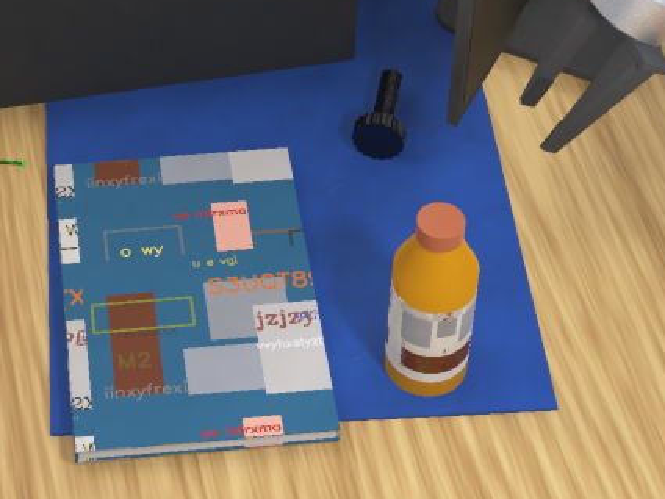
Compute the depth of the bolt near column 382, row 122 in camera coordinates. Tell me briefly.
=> 1.52 metres, roughly.
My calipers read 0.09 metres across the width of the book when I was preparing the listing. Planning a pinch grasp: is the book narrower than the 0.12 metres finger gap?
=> Yes
